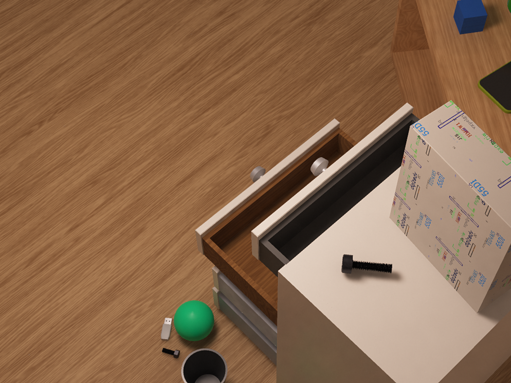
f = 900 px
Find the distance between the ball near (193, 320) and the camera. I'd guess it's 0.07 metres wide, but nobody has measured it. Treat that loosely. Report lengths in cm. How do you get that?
Real size ≈ 6.5 cm
Edges: (173, 320), (213, 320)
Size in pixels = 213 - 173 = 40 px
Distance from the camera = focal length × real size / size in pixels = 900 × 6.5 / 40 = 146.2 cm
